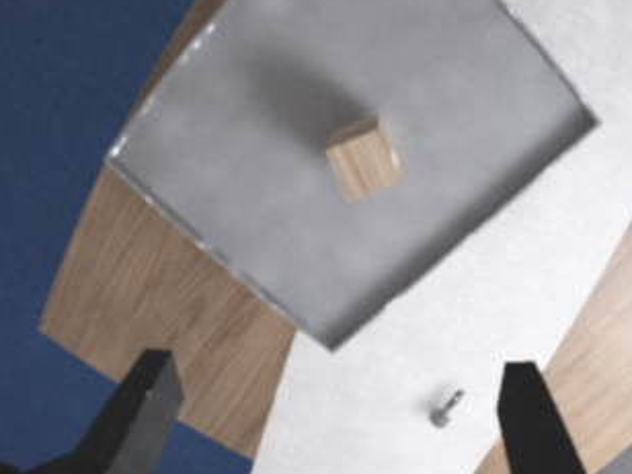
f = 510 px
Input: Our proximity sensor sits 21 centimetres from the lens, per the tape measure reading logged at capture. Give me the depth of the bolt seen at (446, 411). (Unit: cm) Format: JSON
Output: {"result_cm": 42.6}
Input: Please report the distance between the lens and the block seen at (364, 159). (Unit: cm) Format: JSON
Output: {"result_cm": 30.3}
